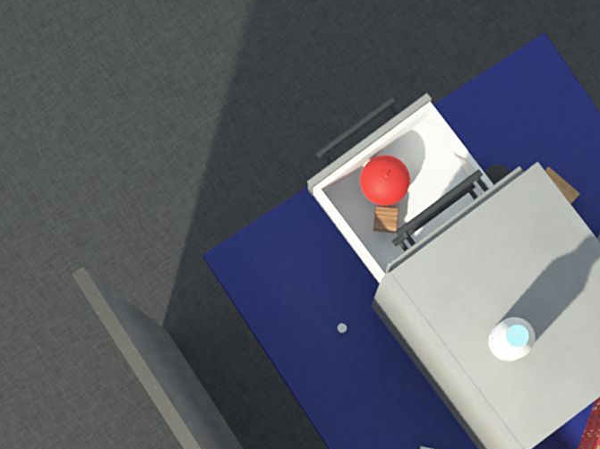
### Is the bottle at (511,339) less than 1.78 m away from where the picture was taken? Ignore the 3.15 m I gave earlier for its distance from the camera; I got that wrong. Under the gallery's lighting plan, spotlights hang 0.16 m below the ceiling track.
no

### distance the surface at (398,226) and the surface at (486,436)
0.4 m

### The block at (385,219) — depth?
Approximately 3.09 m.

